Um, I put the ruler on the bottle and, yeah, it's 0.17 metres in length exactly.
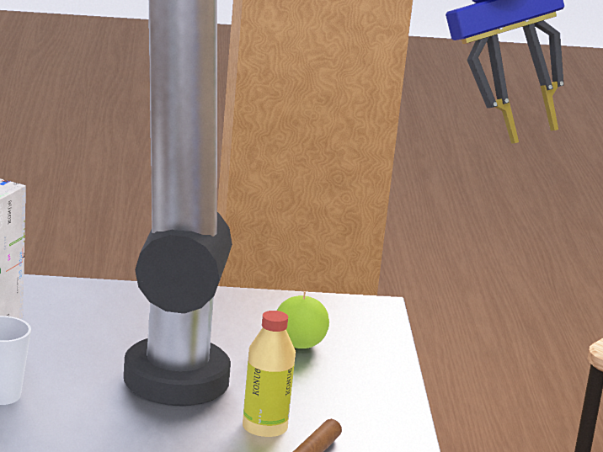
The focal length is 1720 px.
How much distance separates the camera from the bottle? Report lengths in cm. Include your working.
Physical size ≈ 17.0 cm (given)
Opposite edges: (264, 436), (275, 310)
Size in the image = √((275 - 264)² + (436 - 310)²) = 126 px
Depth = focal length × physical size / size in the image = 1720 × 17.0 / 126 = 232.1 cm
